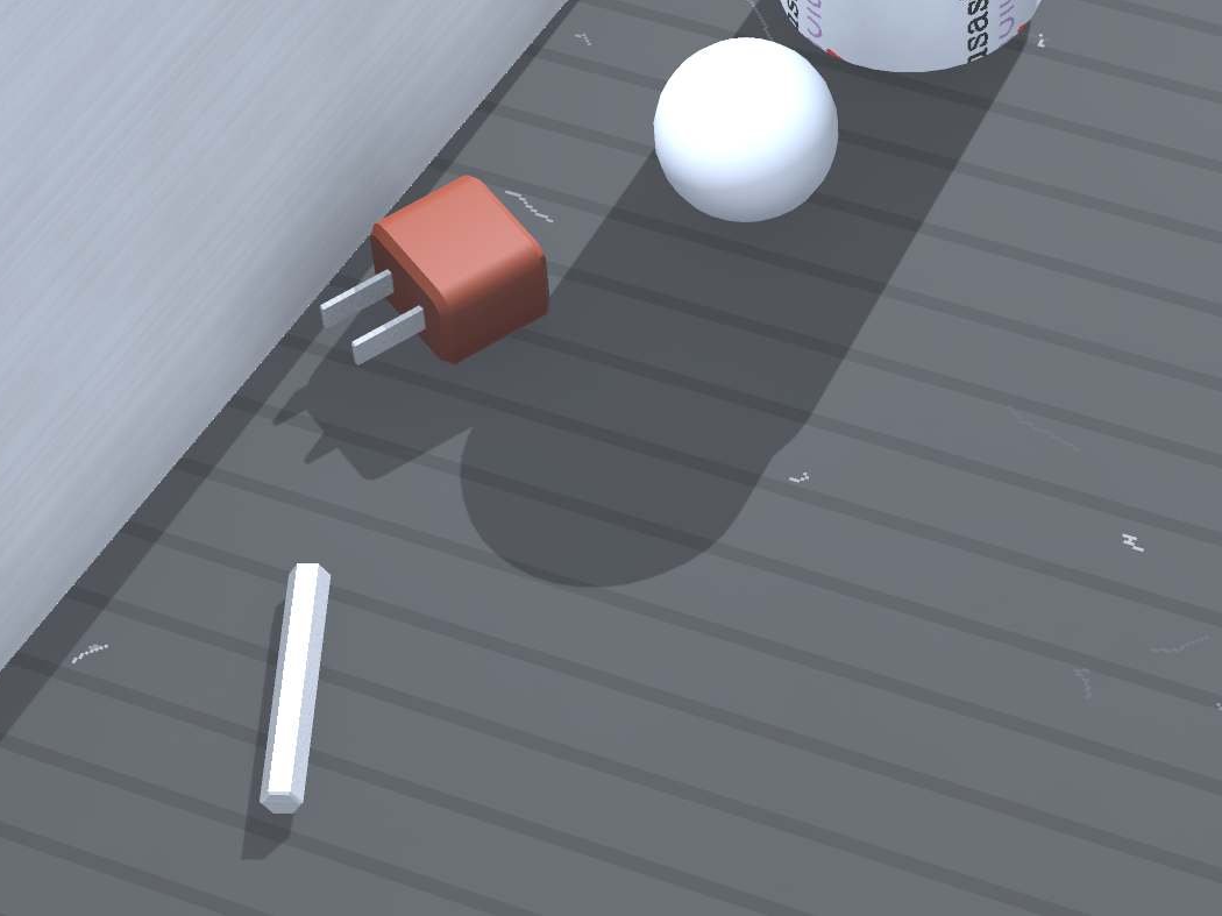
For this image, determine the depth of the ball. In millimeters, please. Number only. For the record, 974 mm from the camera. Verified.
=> 974
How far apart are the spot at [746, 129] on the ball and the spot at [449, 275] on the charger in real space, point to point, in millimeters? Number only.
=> 70
